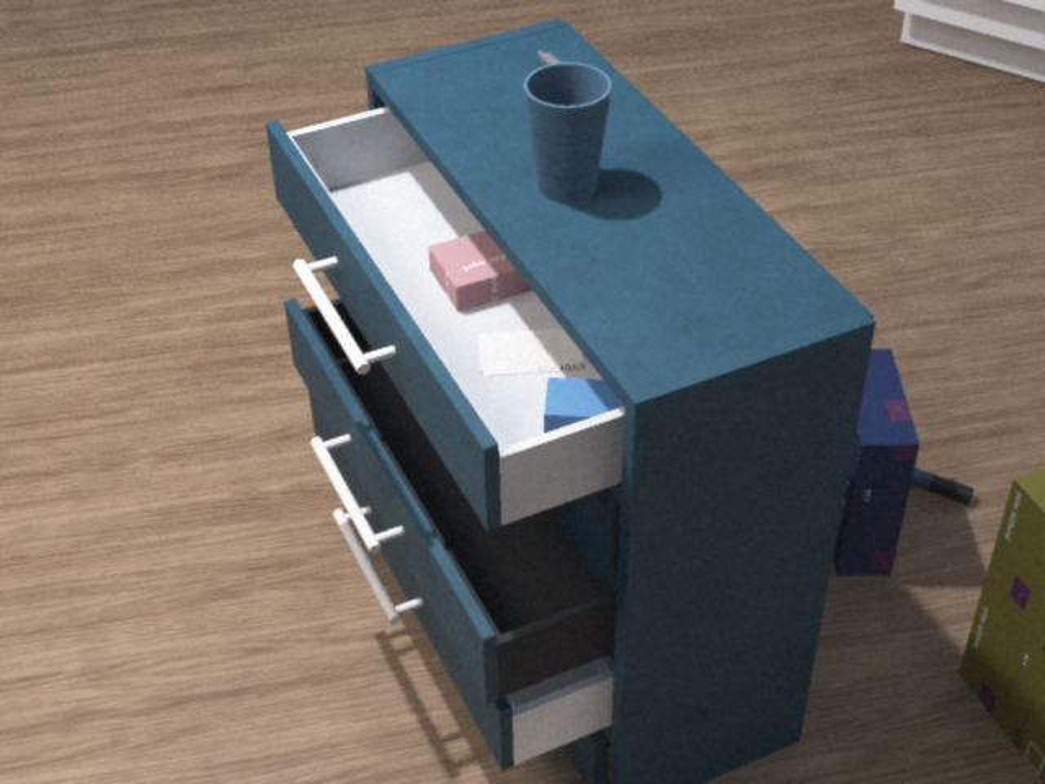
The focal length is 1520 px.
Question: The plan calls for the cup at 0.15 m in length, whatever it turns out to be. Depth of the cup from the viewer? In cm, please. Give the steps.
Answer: Physical size ≈ 11.3 cm
Endpoints: (568, 62), (568, 201)
Size in the image = 201 − 62 = 139 px
Distance = focal length × physical size / size in the image = 1520 × 11.3 / 139 = 123.6 cm
